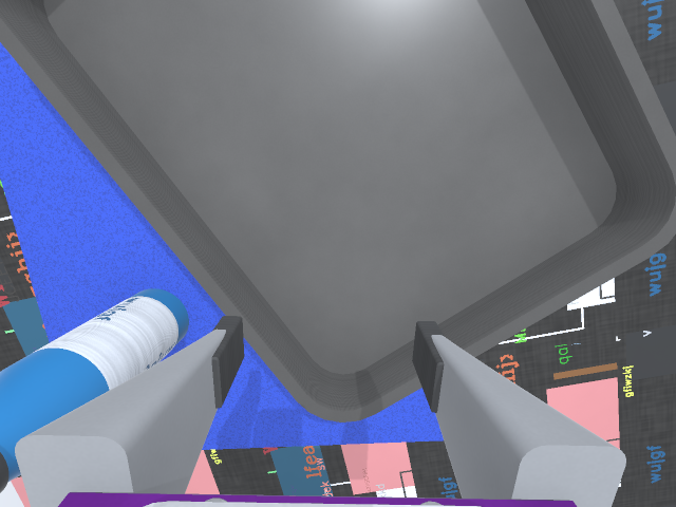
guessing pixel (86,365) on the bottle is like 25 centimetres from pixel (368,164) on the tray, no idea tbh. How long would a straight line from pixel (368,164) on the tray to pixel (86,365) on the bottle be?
Roughly 17.4 centimetres
